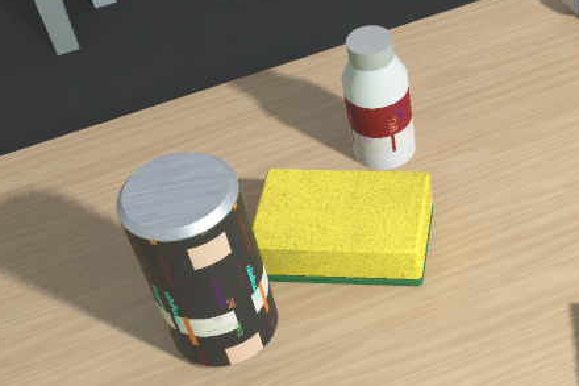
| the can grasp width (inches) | 2.5 |
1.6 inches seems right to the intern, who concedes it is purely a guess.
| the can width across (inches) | 2.5 |
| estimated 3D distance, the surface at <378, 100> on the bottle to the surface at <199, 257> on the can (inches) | 7.5 |
